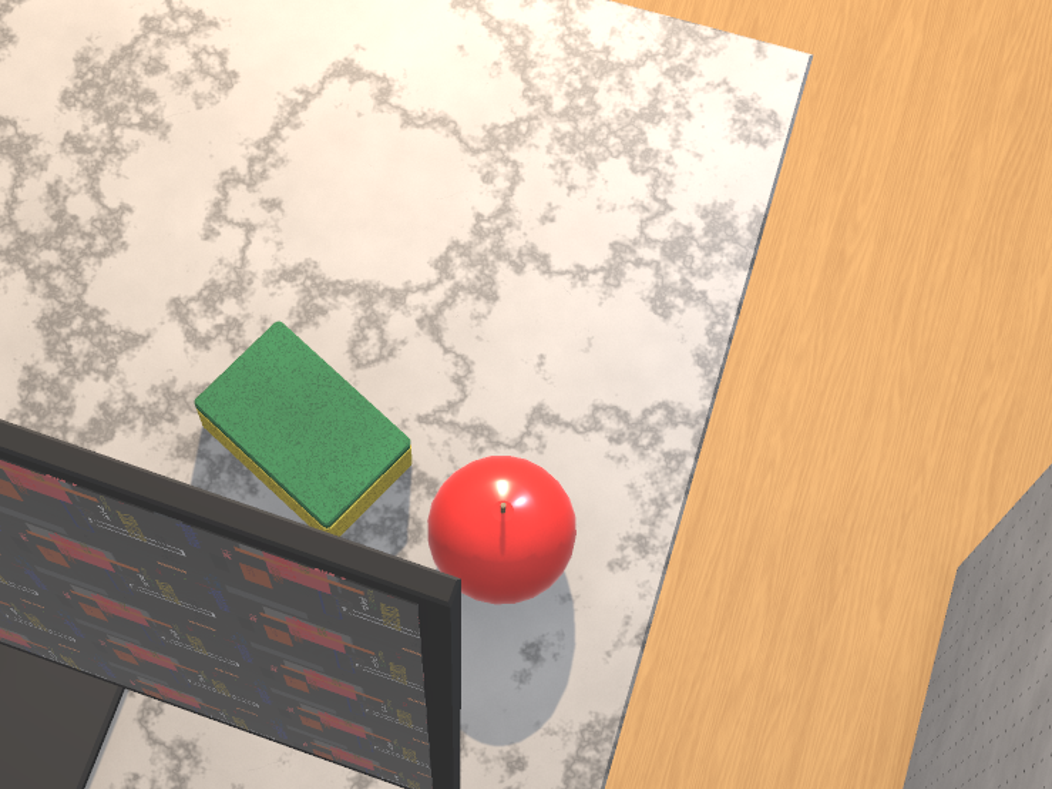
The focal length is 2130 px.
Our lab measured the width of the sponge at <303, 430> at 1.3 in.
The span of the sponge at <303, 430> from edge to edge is 1.3 in.
